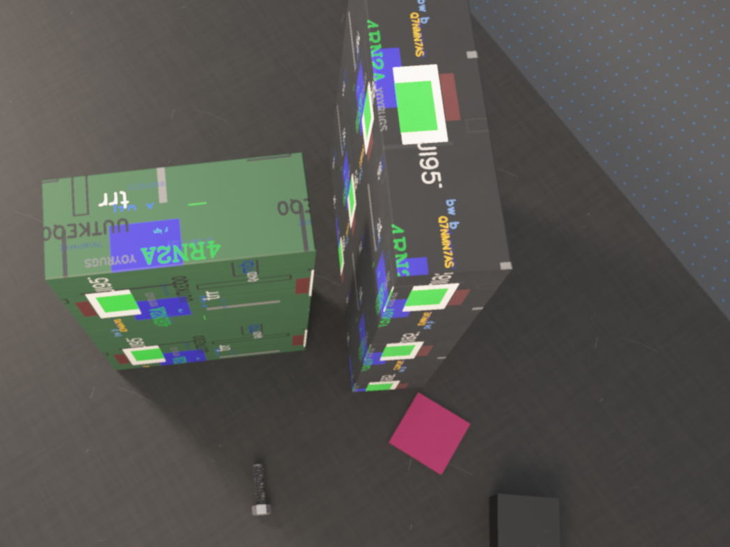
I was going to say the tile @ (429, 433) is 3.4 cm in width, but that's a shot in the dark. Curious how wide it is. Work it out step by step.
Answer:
Depth ≈ 71.3 cm
Edge pixels: (403, 418), (455, 449)
Size in the image = √((455 − 403)² + (449 − 418)²) = 61 px
Focal length ≈ 910 px
True size = depth × size in the image ÷ focal length = 71.3 × 61 ÷ 910 = 4.8 cm
